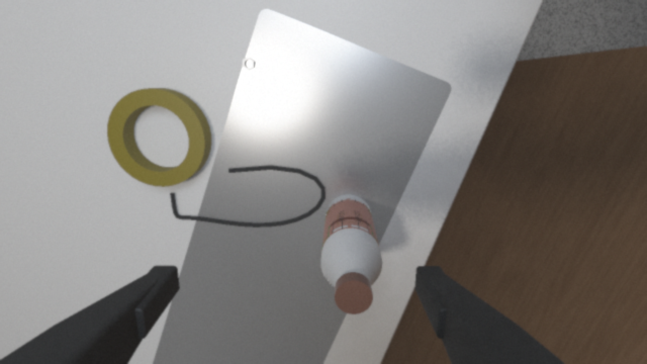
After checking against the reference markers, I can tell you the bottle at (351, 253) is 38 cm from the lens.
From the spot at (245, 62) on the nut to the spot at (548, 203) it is 74.4 cm.
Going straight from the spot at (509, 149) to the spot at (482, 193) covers 16.1 cm.
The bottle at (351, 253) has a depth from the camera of 38 cm.
